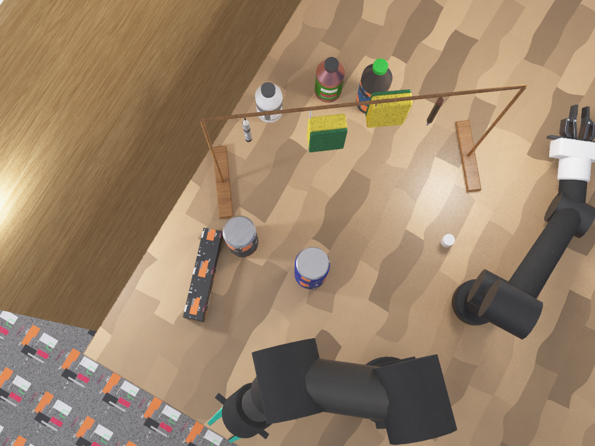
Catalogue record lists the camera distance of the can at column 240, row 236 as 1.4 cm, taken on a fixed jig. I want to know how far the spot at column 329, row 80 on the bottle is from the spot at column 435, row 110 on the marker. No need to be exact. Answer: approximately 0.3 m
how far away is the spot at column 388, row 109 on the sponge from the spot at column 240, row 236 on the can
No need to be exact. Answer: approximately 0.4 m
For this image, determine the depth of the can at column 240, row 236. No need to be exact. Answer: 1.4 cm can't be right. It looks like about 1.4 m.
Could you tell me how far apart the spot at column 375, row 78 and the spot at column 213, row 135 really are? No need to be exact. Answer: approximately 1 m
